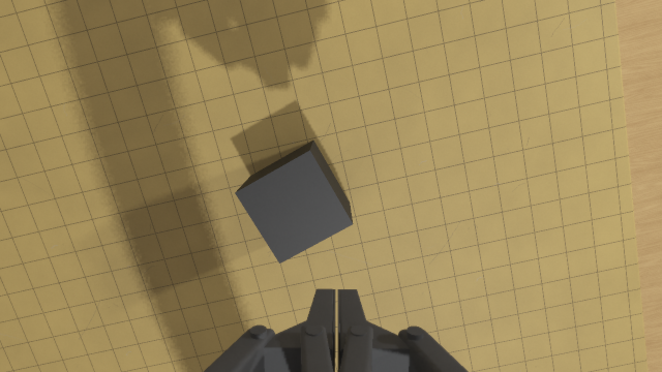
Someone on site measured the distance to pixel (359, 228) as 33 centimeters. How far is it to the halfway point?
16.5 centimeters

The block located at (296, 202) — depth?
27.1 centimeters

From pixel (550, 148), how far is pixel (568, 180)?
2.8 centimeters

